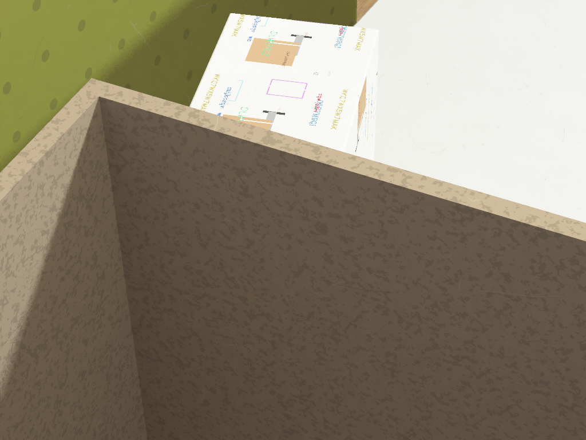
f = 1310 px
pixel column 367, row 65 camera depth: 518 mm
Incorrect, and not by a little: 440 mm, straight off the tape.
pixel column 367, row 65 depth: 440 mm
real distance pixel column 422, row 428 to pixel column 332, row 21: 940 mm
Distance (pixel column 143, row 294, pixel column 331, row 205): 95 mm
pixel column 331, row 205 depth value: 373 mm
